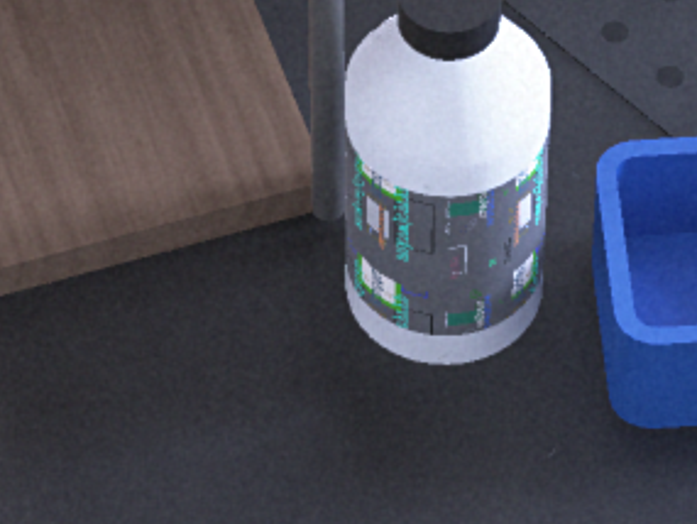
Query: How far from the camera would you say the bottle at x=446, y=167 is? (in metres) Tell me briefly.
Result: 1.58 meters or so.
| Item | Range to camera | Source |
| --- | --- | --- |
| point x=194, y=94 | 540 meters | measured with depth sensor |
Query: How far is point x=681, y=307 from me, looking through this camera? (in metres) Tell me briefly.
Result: 1.67 meters from the camera.
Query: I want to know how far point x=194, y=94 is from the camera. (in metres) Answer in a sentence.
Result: I think there's been a mix-up: it looks like 1.71 meters, not 540 meters.
